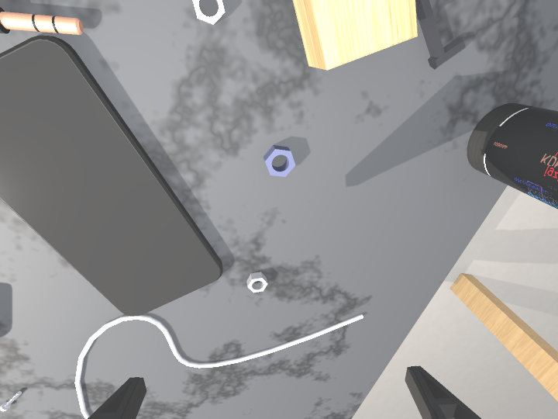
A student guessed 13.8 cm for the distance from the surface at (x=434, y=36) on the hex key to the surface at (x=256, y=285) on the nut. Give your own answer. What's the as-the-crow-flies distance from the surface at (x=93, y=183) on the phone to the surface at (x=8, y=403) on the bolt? 20.9 cm
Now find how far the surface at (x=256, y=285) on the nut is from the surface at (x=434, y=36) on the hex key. 18.9 cm
